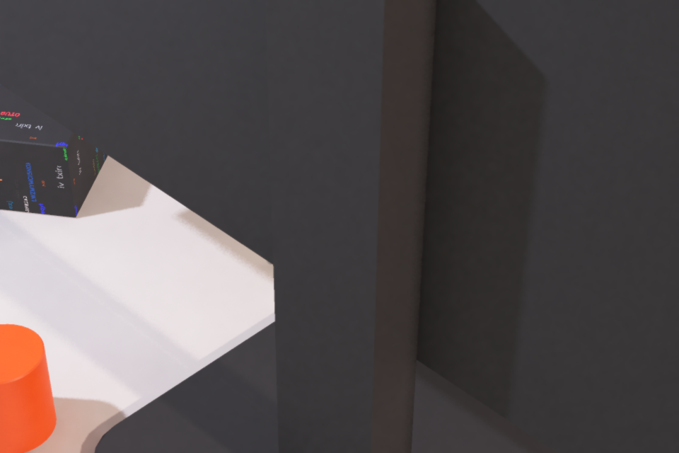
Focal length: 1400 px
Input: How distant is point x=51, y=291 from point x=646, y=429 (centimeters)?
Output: 37.5 cm
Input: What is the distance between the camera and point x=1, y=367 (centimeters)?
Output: 63.4 cm
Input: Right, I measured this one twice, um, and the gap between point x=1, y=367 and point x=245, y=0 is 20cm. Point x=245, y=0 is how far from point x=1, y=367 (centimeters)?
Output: 20 cm
